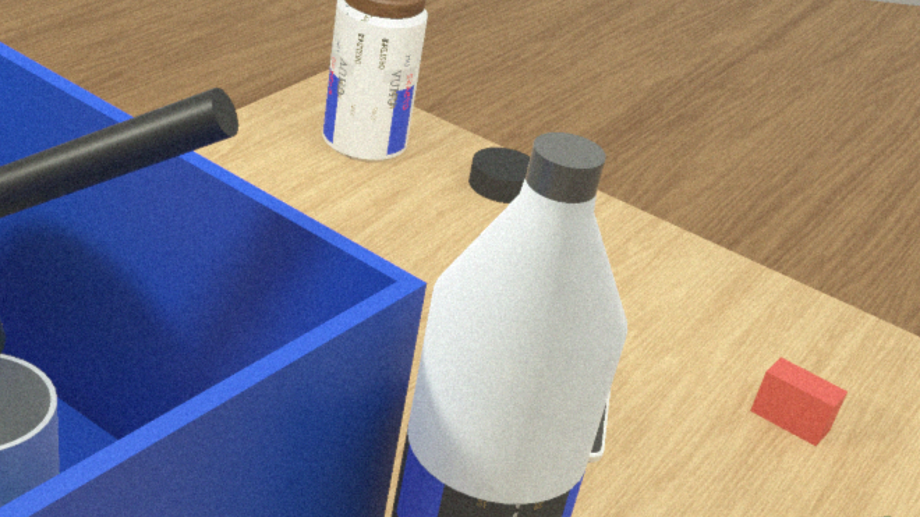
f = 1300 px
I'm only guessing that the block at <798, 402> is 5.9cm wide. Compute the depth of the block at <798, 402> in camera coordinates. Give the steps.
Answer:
True span ≈ 5.7 cm
Edge pixels: (761, 382), (834, 420)
Apparent span = √((834 - 761)² + (420 - 382)²) = 82 px
Distance from the camera = focal length · true span / apparent span = 1300 · 5.7 / 82 = 90.4 cm
